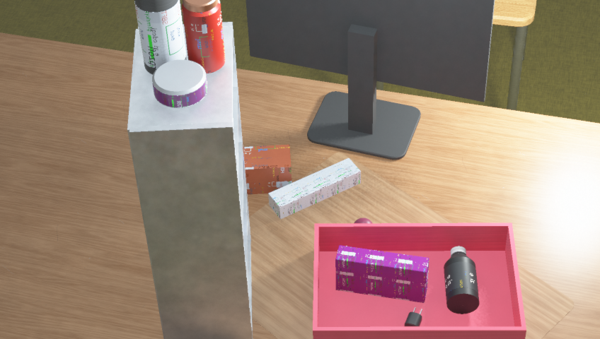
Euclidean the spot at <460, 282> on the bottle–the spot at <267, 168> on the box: 0.47 m
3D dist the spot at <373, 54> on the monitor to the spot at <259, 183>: 0.35 m
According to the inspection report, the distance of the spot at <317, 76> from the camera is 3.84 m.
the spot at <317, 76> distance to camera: 3.84 m
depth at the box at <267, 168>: 2.53 m
